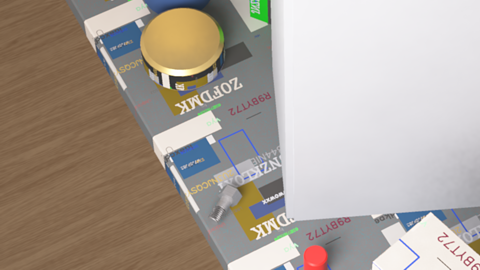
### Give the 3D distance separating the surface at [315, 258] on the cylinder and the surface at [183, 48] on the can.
0.27 metres

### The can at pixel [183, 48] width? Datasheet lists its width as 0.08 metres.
0.08 metres

